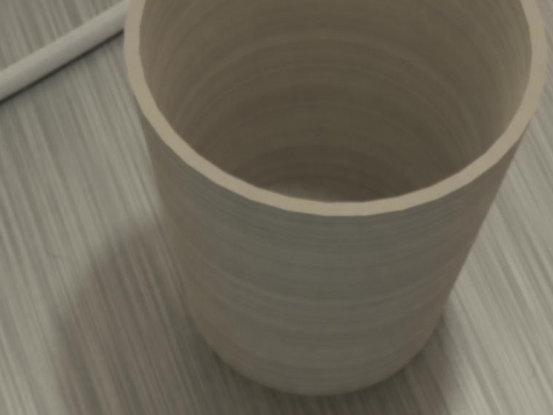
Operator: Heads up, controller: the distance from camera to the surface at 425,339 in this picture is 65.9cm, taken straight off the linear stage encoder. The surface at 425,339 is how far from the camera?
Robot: 65.9cm
